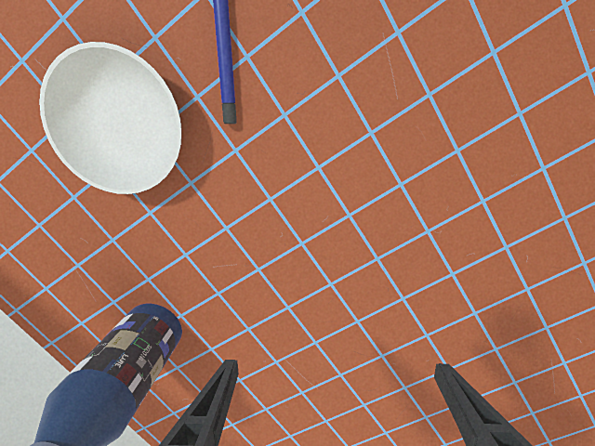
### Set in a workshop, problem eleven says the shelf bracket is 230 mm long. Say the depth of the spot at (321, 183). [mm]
Approximately 235 mm

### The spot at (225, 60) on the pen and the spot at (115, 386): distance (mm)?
Approximately 236 mm

